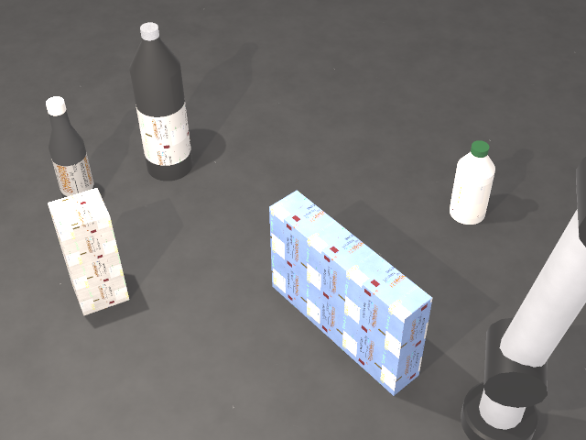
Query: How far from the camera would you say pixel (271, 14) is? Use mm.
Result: roughly 2012 millimetres
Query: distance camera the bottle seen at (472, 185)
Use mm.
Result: roughly 1458 millimetres
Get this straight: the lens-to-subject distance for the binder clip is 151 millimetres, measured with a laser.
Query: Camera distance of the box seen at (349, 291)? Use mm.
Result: roughly 1225 millimetres
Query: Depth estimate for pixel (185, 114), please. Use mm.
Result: roughly 1542 millimetres
